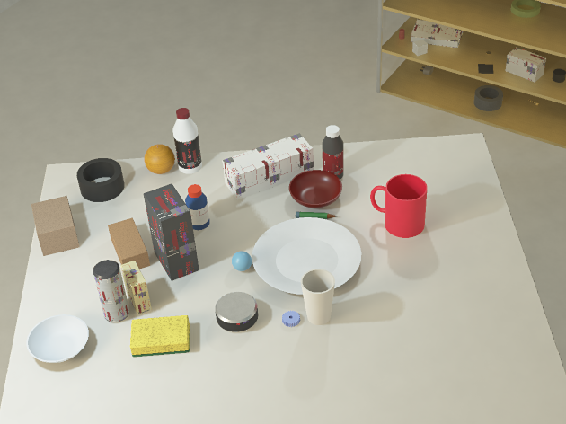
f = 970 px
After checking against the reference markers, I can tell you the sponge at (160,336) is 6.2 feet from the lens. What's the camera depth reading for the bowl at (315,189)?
7.3 feet

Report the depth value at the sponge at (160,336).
6.2 feet

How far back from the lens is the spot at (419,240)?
6.9 feet

